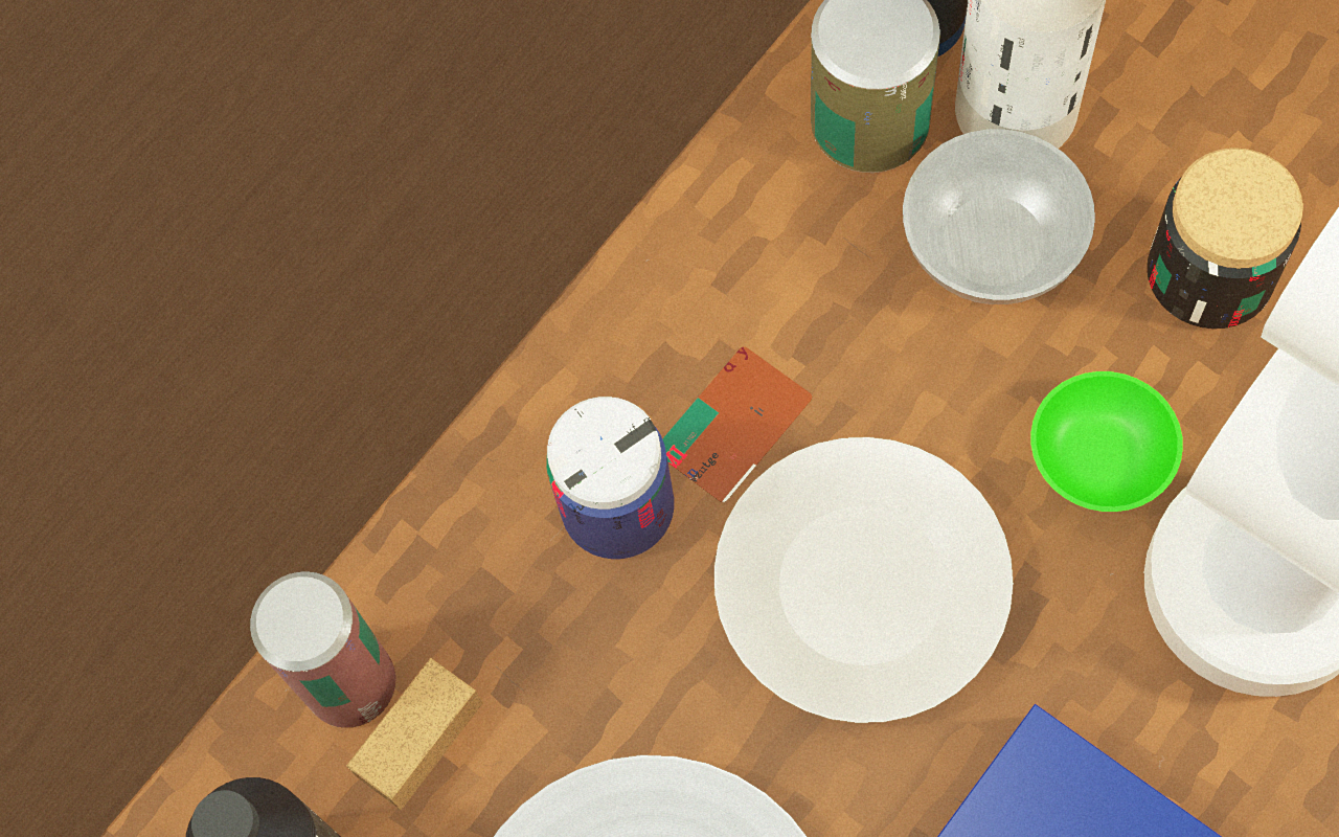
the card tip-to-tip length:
85 millimetres
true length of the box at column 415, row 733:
75 millimetres
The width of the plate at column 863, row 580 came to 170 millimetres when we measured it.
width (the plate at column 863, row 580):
170 millimetres
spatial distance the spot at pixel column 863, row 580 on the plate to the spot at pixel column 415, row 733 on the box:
272 millimetres
